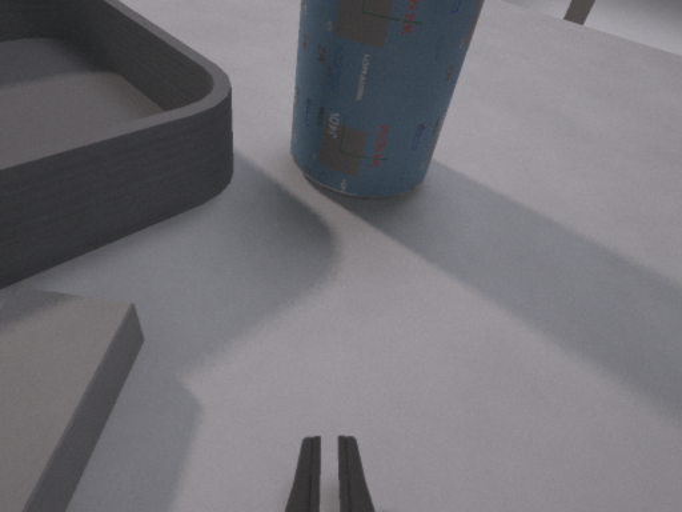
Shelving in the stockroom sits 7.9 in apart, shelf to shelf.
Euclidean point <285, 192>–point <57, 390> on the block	4.5 in.
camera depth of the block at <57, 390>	3.9 in.
